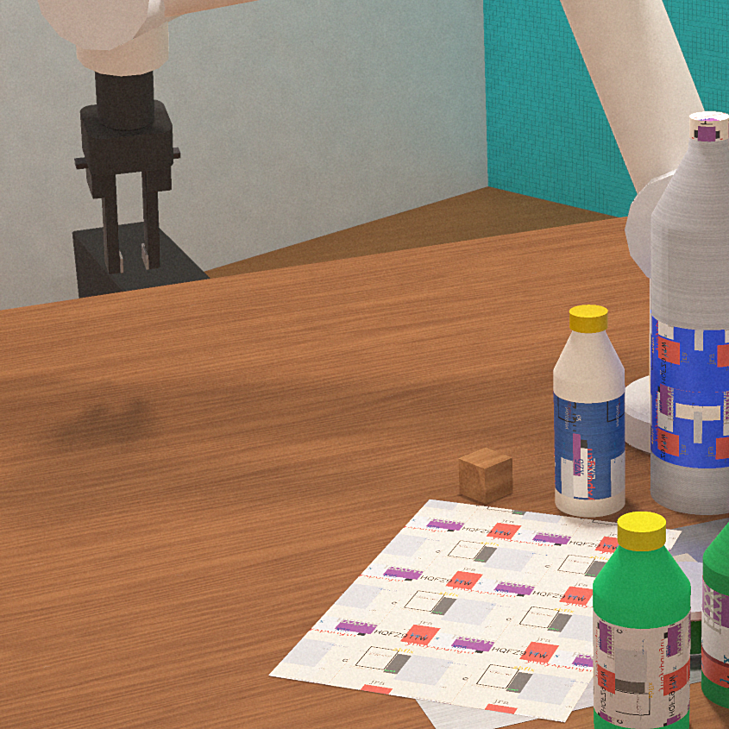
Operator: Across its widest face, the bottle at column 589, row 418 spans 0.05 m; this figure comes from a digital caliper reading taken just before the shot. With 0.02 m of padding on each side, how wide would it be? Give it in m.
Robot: 0.09
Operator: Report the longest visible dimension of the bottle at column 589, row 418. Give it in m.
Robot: 0.15
